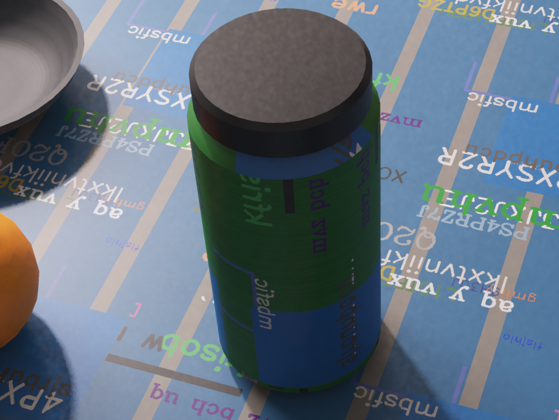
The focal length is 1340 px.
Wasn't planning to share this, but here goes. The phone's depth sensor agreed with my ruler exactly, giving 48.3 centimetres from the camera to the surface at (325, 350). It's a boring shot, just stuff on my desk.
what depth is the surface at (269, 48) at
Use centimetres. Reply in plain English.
42.7 centimetres.
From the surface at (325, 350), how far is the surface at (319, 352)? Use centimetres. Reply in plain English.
I get 0.2 centimetres.
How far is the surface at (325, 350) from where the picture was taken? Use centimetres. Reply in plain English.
The camera is 48.3 centimetres from the surface at (325, 350).
